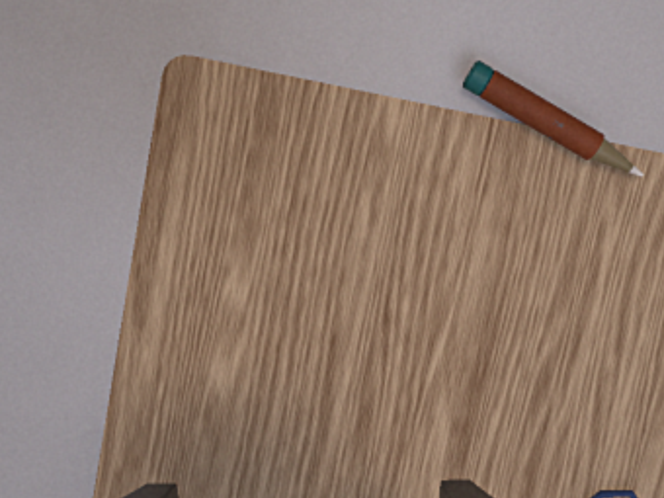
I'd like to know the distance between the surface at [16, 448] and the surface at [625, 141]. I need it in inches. approx 11.8 in
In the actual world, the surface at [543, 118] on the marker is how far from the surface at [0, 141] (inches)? That's roughly 9 in.
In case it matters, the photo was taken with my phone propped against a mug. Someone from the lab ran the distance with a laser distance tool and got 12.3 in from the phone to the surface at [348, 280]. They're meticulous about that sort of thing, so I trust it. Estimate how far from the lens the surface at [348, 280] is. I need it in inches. That's 12.3 in.
